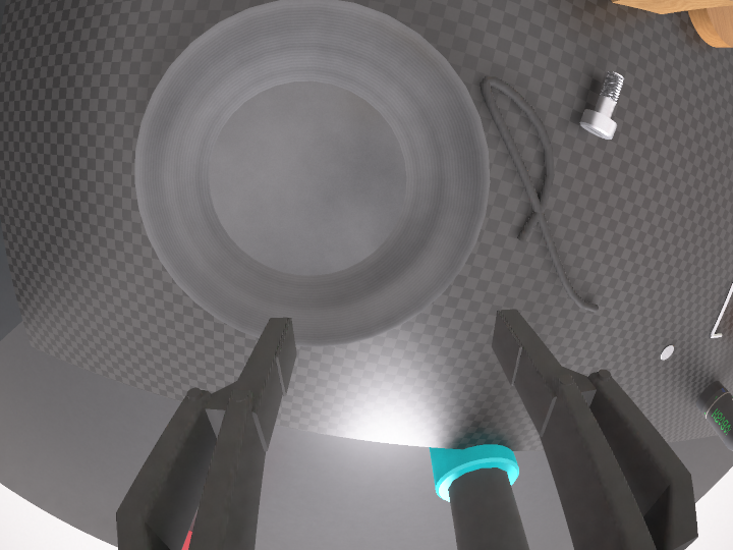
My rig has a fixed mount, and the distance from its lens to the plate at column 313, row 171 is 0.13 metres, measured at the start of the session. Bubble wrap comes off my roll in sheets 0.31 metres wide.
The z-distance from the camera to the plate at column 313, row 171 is 0.13 metres.
